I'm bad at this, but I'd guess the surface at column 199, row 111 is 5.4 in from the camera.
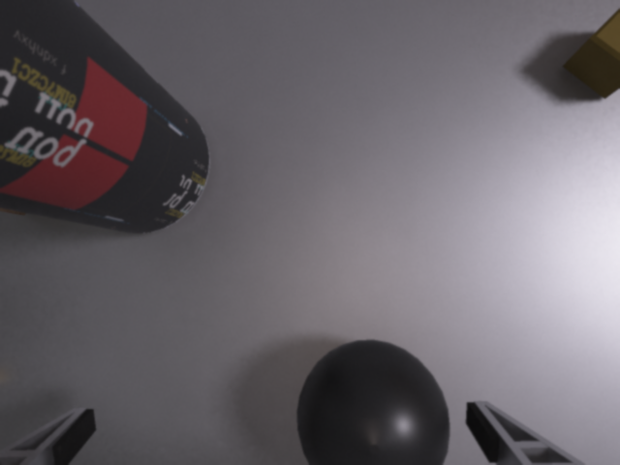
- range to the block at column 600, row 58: 4.8 in.
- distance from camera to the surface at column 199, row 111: 6 in.
